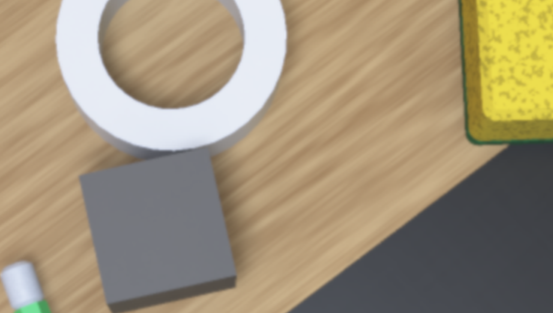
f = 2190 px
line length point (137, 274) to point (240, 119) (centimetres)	4
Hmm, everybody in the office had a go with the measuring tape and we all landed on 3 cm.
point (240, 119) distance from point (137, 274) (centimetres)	3
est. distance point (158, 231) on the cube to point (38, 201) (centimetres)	3
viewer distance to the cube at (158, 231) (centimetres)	33
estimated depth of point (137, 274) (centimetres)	33
